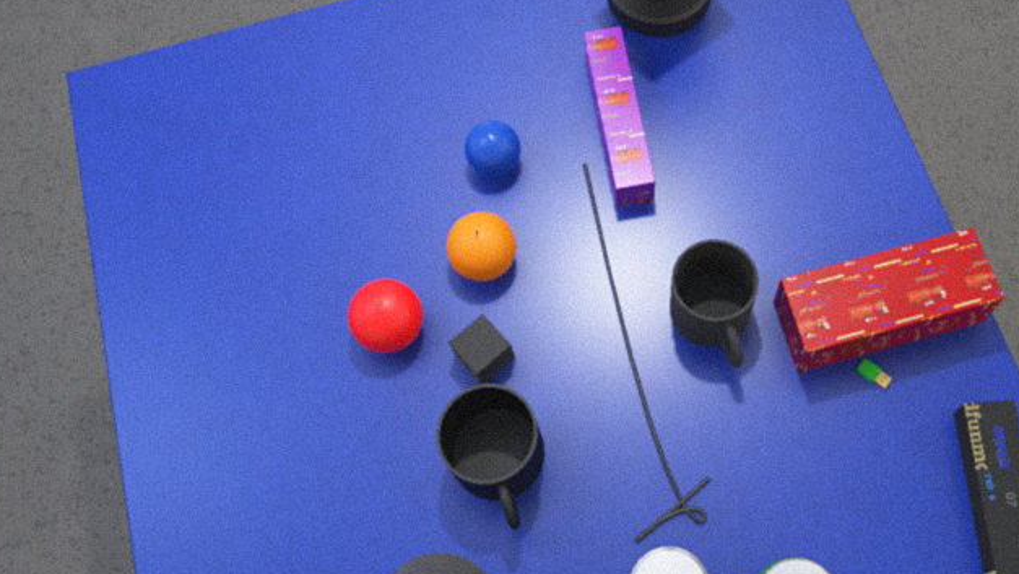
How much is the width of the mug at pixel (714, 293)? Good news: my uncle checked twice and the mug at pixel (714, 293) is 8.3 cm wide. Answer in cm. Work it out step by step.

Actual span ≈ 8.3 cm, as given
Answer: 8.3 cm
